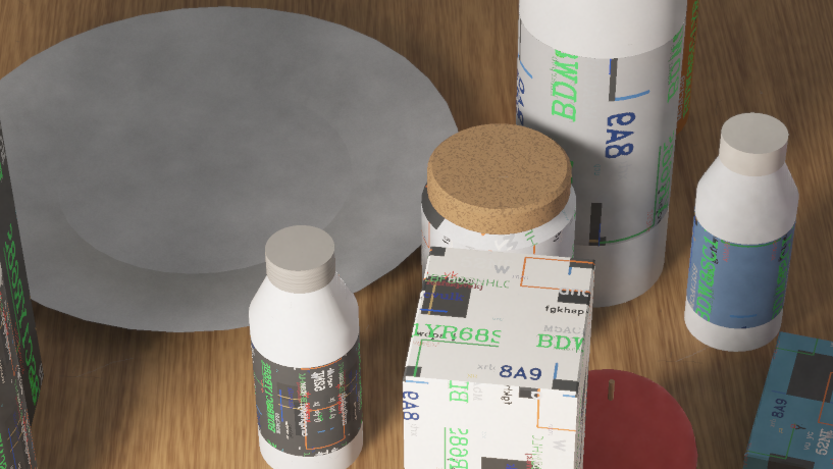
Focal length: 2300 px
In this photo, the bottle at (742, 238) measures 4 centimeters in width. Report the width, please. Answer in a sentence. That's given as 4 centimeters.
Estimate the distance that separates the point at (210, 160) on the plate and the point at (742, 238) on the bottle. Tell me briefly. Straight line: 27 centimeters.
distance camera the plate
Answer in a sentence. That's 107.7 centimeters.
